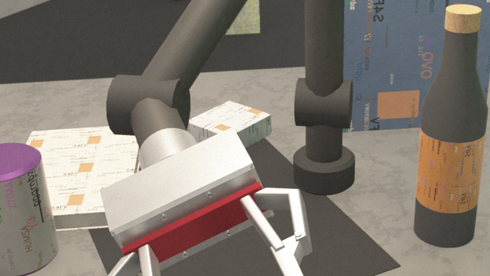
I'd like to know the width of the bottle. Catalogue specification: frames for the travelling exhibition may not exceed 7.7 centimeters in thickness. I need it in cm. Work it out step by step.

Depth ≈ 64.6 cm
Edge pixels: (420, 122), (485, 129)
Size in the image = sqrt((485 - 420)^2 + (129 - 122)^2) = 65 px
Focal length ≈ 700 px
Actual size = depth * size in the image / focal length = 64.6 * 65 / 700 = 6.0 cm
